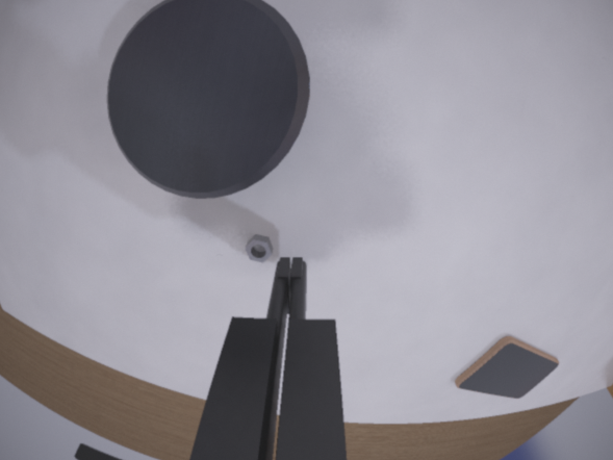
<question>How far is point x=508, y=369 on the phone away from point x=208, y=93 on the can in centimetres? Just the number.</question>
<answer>31.4</answer>
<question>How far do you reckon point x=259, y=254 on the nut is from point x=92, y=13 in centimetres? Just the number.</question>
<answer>17.3</answer>
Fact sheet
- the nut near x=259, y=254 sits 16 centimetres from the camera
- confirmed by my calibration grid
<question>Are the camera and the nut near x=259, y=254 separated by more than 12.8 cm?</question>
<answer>yep</answer>
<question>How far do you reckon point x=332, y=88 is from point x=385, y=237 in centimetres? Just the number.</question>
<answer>8.4</answer>
